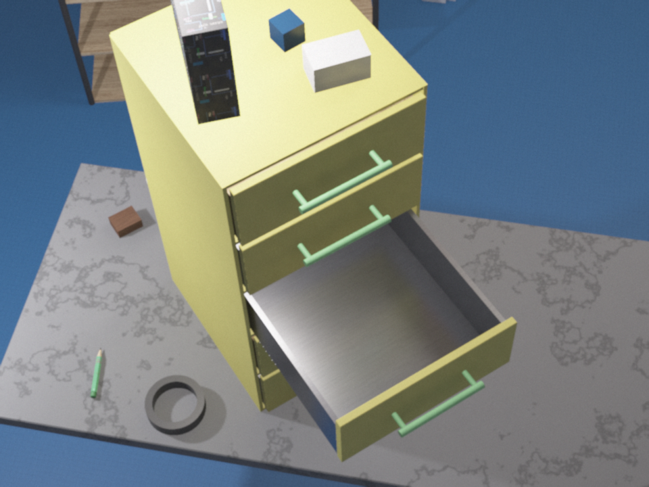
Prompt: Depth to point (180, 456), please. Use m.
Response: 2.57

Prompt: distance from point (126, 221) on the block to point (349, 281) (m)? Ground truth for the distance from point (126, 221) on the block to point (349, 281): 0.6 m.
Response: 0.6

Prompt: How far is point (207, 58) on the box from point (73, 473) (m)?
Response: 1.52

